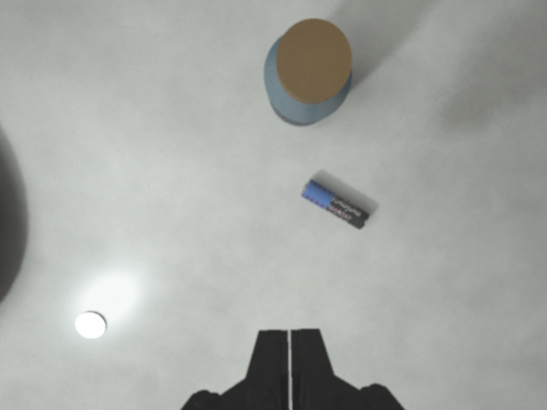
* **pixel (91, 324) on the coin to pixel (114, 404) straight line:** 7.5 centimetres
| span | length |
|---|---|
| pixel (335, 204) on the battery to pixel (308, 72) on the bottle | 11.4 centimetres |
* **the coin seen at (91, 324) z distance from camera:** 26.5 centimetres
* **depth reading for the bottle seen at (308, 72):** 13.3 centimetres
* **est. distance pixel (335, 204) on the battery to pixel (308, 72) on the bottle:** 11.4 centimetres
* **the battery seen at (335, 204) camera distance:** 23 centimetres
